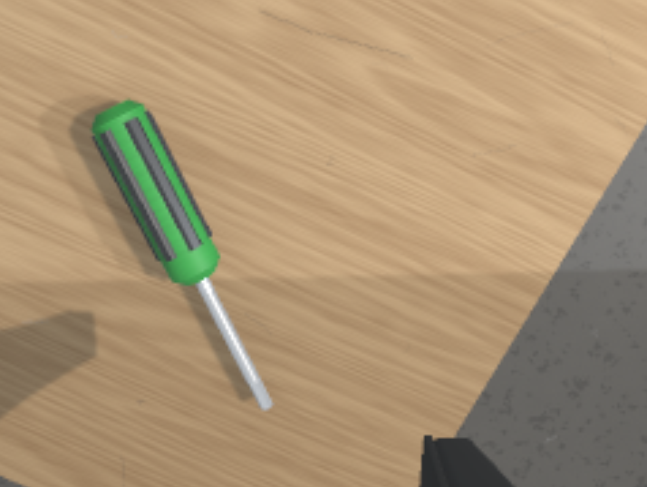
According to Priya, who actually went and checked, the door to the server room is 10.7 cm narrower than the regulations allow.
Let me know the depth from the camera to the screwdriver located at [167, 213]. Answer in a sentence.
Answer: Along the camera's viewing axis, the screwdriver located at [167, 213] is 20.5 cm out.
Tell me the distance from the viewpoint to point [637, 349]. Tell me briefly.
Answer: The camera is separated from point [637, 349] by 23.8 cm.
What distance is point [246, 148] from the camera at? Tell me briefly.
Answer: In camera coordinates, point [246, 148] has a depth of 21.7 cm.
